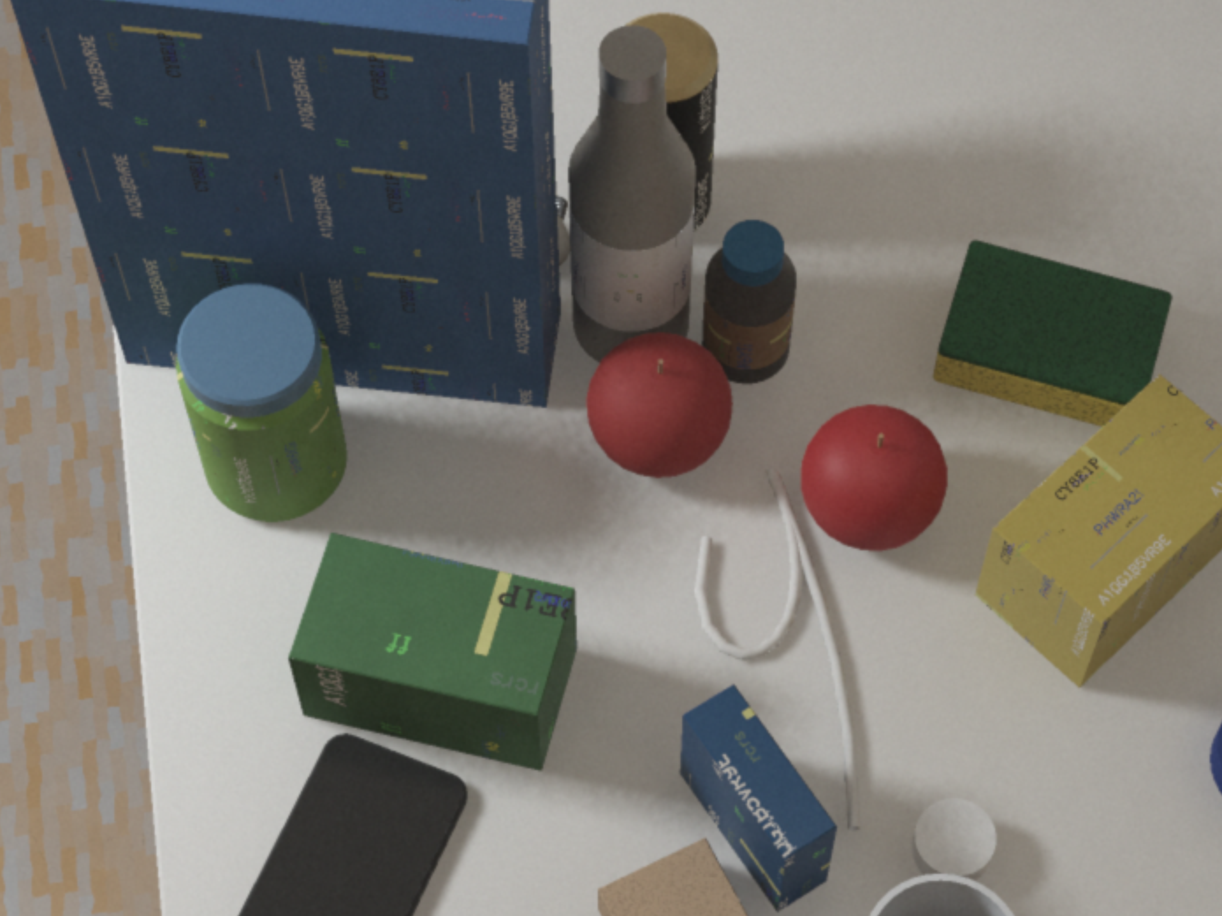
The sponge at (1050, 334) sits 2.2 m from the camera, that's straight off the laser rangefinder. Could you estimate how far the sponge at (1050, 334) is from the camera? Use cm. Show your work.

Distance from the camera ≈ 220.0 cm, as given
No estimate is needed, so the answer is 220.0 cm.
